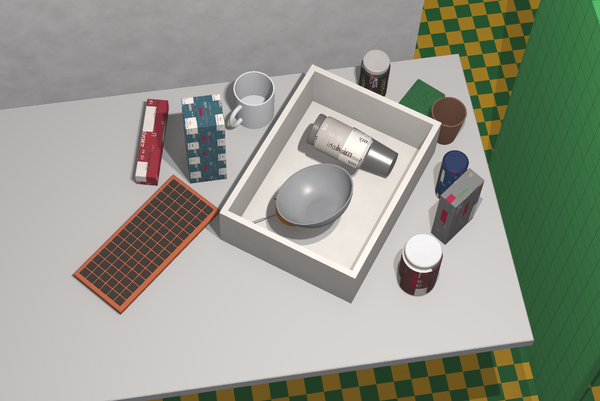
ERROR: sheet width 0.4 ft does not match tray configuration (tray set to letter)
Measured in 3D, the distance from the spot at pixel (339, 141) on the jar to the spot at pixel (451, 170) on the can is 0.8 ft.
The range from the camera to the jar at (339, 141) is 8.8 ft.
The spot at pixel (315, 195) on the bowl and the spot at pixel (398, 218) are 0.6 ft apart.
